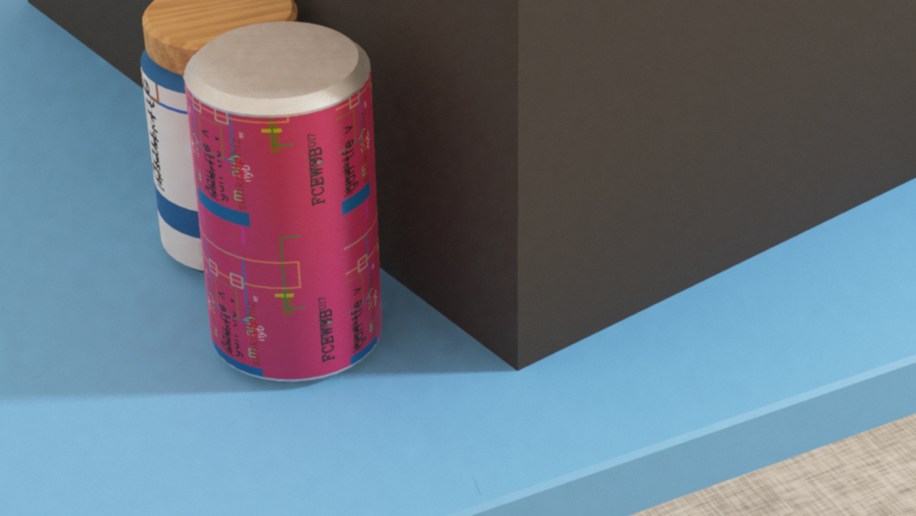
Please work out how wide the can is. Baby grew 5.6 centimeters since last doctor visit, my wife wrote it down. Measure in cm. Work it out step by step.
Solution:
Depth ≈ 71.4 cm
Edges: (198, 206), (376, 198)
Span in pixels = √((376 - 198)² + (206 - 198)²) = 178 px
Focal length ≈ 1970 px
Real span = depth · span in pixels / focal length = 71.4 · 178 / 1970 = 6.5 cm
